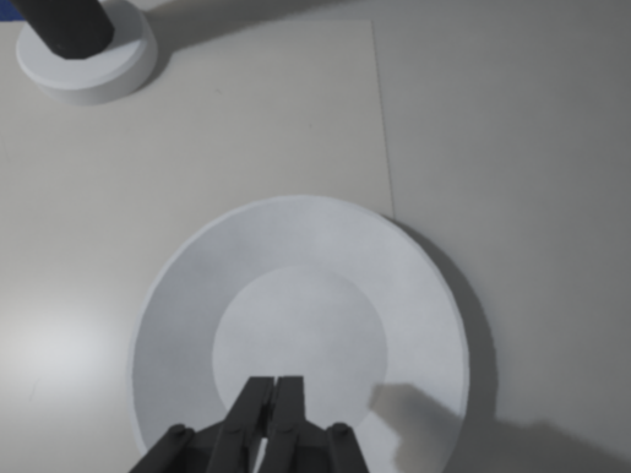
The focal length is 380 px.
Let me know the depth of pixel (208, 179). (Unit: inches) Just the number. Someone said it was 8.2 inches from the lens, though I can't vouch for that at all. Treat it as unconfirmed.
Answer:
9.8
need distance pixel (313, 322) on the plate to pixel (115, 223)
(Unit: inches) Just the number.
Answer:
5.4
